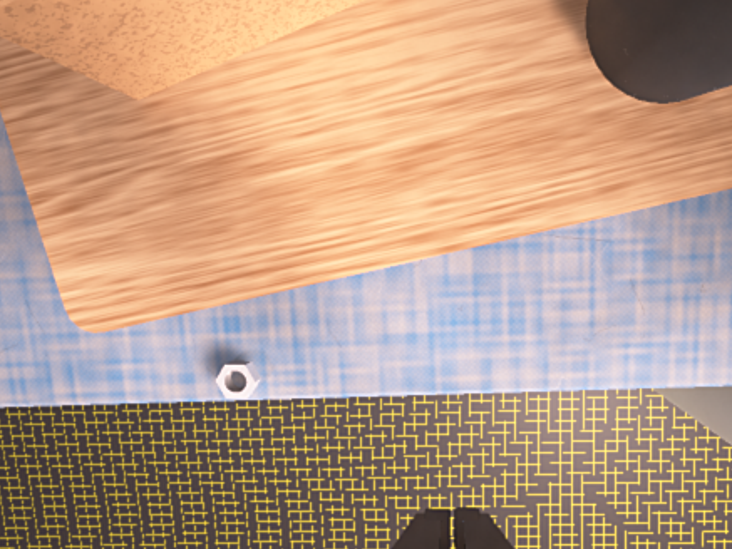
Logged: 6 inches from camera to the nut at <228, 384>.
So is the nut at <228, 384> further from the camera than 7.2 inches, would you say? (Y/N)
N
